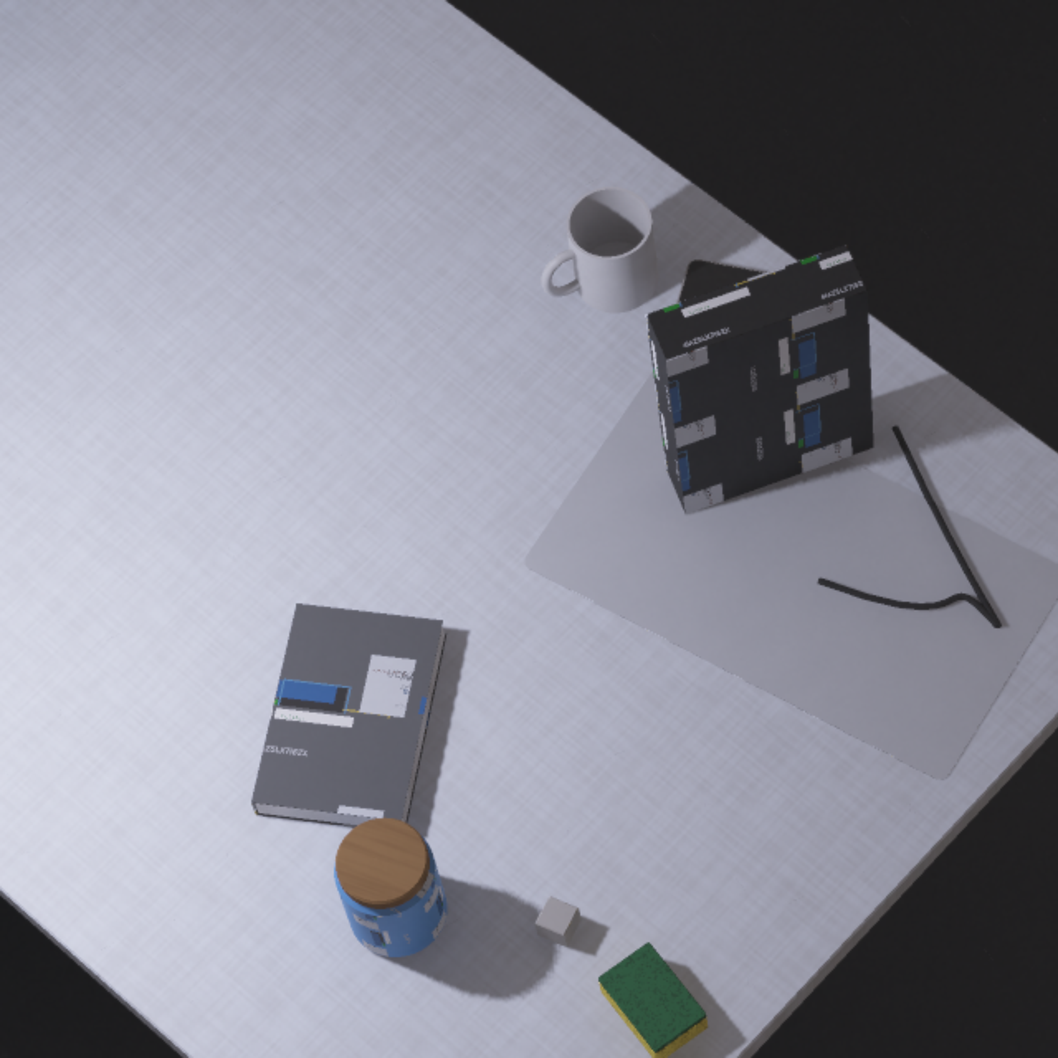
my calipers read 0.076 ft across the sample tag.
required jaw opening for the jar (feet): 0.3
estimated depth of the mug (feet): 12.7
